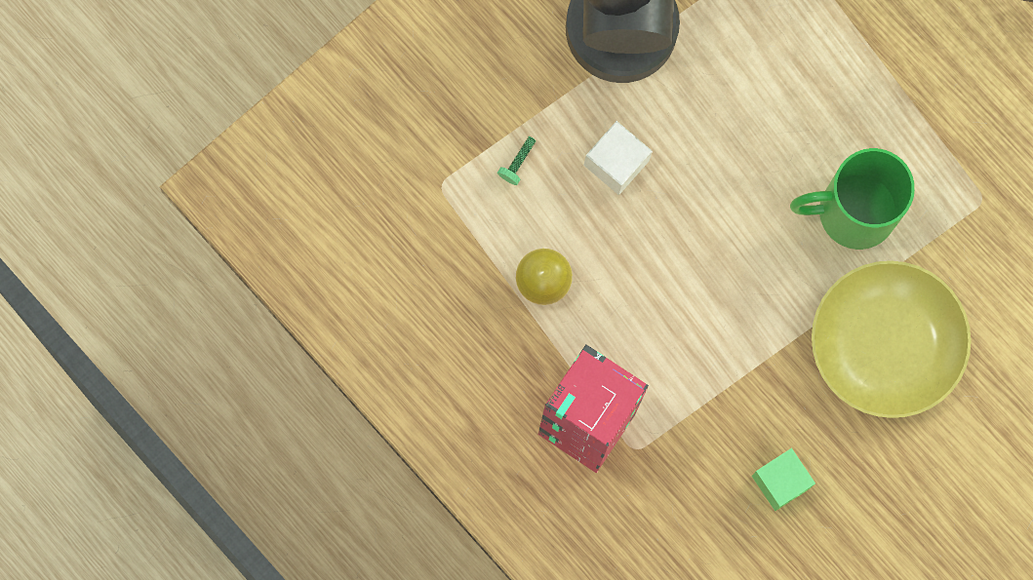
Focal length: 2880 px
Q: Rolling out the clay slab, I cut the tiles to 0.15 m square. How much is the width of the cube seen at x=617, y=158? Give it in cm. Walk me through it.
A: Distance from the camera ~ 288.0 cm
Edges: (599, 141), (636, 174)
Apparent size = sqrt((636 - 599)**2 + (174 - 141)**2) = 50 px
True size = distance from the camera * apparent size / focal length = 288.0 * 50 / 2880 = 5.0 cm
